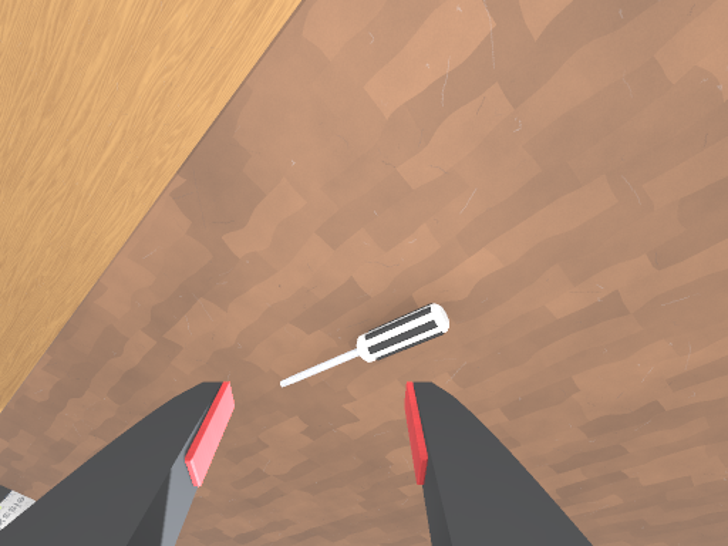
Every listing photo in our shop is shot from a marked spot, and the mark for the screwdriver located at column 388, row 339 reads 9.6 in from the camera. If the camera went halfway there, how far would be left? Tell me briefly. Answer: That would be 4.8 in.
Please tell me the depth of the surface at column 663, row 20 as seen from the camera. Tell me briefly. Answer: The range from the camera to the surface at column 663, row 20 is 6 in.
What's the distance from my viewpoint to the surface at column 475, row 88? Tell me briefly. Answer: Measured from the camera, the surface at column 475, row 88 is 6.9 in away.
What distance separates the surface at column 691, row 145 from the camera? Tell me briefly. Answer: The surface at column 691, row 145 has a depth from the camera of 7 in.
